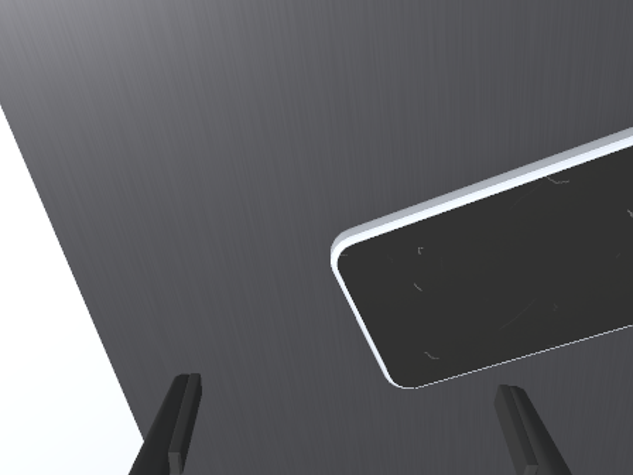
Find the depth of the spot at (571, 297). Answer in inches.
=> 7.8
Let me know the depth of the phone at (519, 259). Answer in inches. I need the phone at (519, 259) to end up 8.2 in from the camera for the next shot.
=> 7.5
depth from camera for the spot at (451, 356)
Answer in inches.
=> 8.4
